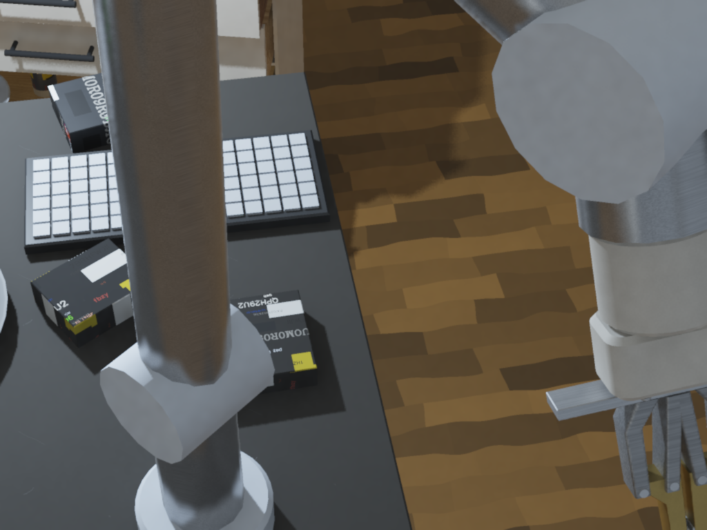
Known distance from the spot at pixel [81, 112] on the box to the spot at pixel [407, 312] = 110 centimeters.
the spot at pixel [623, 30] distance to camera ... 48.5 centimeters
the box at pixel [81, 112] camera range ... 131.9 centimeters
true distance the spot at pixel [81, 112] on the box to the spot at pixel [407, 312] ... 110 centimeters
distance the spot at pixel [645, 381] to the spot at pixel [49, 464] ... 63.2 centimeters
